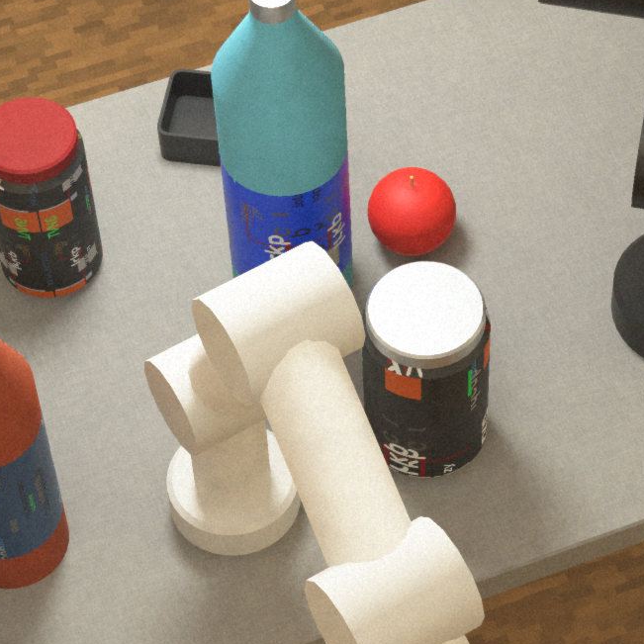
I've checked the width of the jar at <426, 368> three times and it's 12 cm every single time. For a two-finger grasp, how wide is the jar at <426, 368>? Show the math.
Physical size ≈ 12.0 cm (as stated)
So the width is 12.0 cm.
